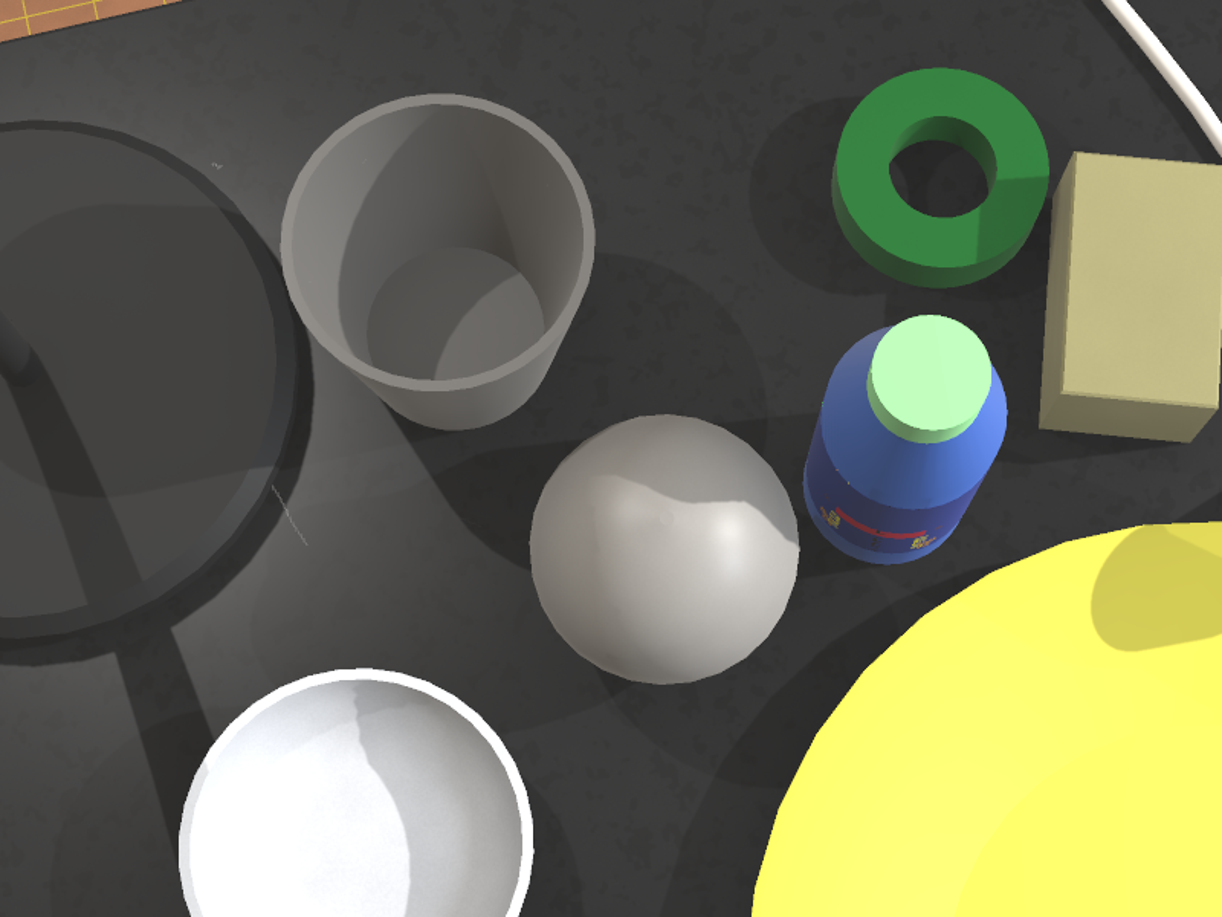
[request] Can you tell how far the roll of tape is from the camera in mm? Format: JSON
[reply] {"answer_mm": 772}
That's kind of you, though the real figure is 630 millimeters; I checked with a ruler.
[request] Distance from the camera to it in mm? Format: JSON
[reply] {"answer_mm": 630}
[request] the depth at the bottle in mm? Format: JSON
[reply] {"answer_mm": 540}
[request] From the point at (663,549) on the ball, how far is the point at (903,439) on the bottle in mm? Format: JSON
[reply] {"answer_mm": 57}
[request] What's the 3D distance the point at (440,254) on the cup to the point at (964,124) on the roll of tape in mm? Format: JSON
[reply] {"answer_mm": 131}
